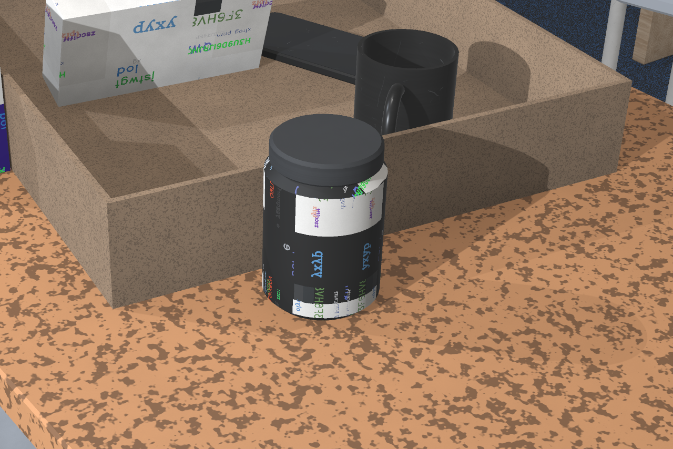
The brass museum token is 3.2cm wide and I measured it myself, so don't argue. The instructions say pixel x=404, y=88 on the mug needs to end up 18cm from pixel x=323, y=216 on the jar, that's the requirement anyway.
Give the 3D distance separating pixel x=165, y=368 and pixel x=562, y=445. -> 22.9cm
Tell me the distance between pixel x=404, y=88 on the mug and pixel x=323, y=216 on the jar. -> 19.9cm
